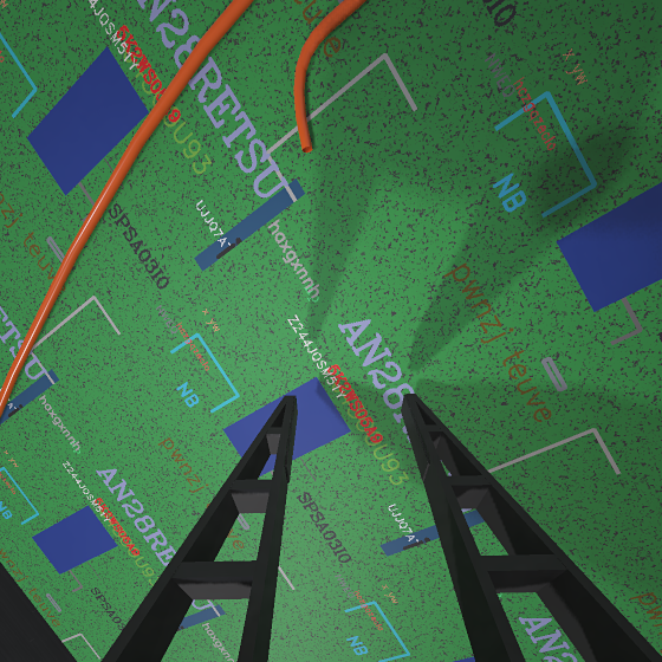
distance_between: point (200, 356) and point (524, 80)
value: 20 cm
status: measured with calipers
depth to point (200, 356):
15 cm
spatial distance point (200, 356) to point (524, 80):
20 cm
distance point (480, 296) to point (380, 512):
13 cm
